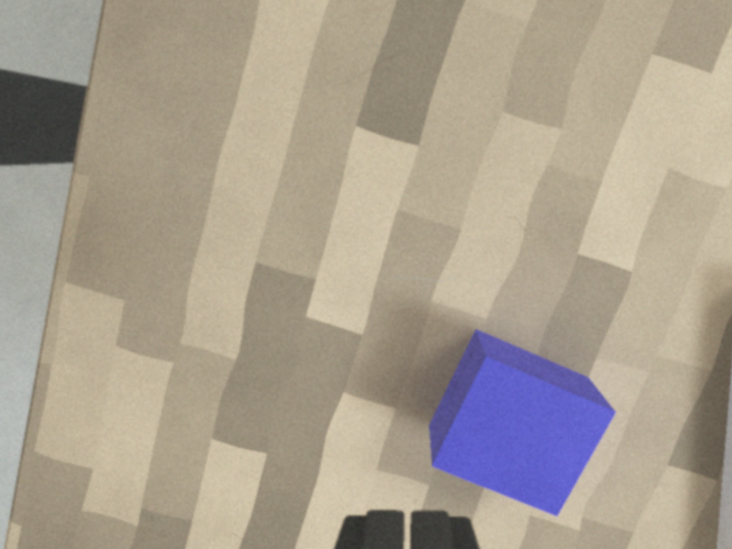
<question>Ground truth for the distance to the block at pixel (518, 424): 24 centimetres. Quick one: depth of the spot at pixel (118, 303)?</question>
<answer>~28 centimetres</answer>
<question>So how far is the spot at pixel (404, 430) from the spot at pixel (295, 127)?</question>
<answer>~14 centimetres</answer>
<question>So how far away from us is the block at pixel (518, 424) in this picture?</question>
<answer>24 centimetres</answer>
